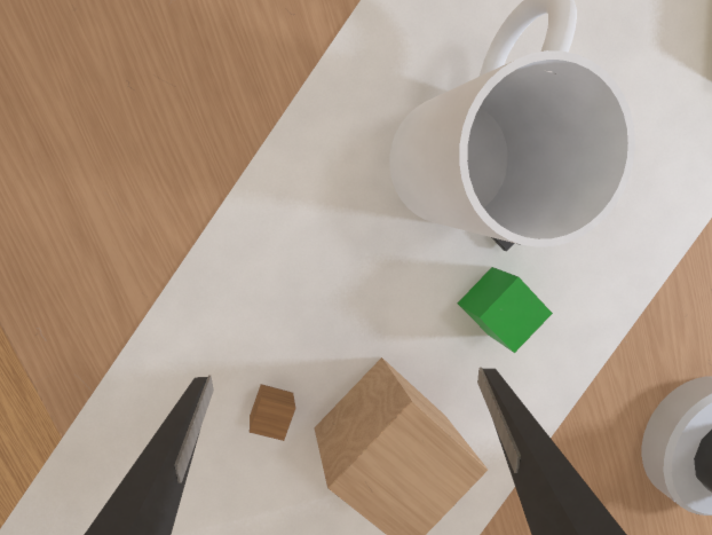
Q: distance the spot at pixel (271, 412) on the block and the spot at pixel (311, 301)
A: ~6.2 cm
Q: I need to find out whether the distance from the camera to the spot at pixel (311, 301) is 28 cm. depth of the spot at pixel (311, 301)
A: It's roughly 26.6 cm from the lens.
